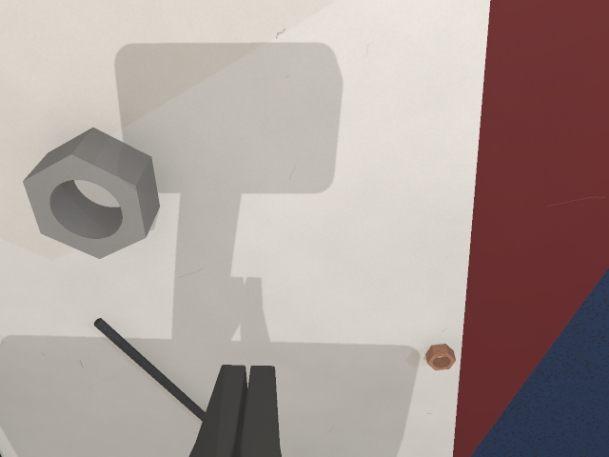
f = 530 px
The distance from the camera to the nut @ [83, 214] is 16.6 centimeters.
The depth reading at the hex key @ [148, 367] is 21.8 centimeters.
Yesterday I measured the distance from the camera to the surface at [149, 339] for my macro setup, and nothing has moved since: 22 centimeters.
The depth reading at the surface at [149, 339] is 22 centimeters.
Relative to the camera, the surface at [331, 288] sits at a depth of 19.9 centimeters.
